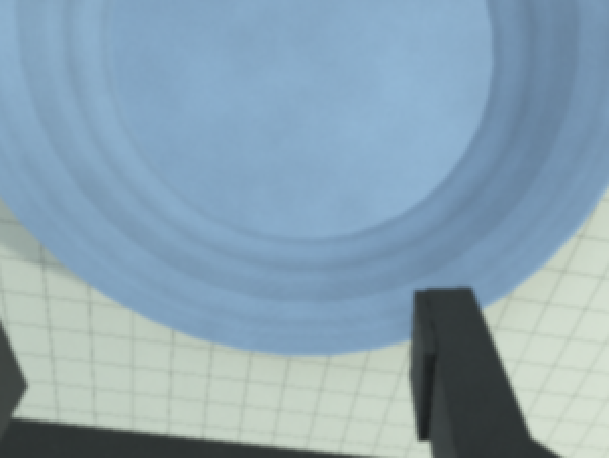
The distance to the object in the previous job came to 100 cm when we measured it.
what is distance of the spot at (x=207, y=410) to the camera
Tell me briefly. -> Maybe 34.3 cm.
